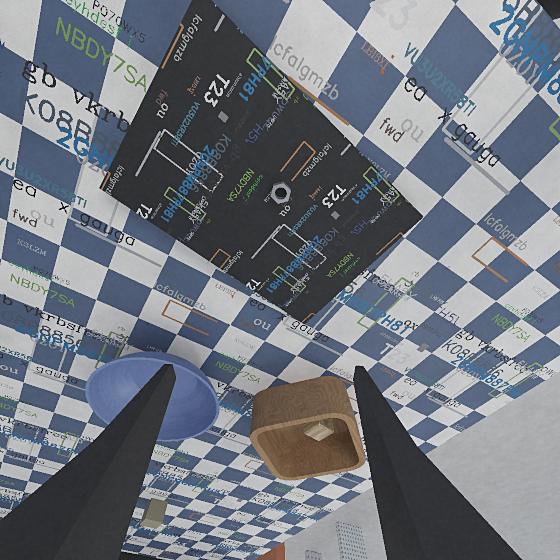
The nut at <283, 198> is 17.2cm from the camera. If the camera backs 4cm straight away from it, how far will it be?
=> 21.2cm
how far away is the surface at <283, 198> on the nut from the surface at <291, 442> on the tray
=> ~27.9cm
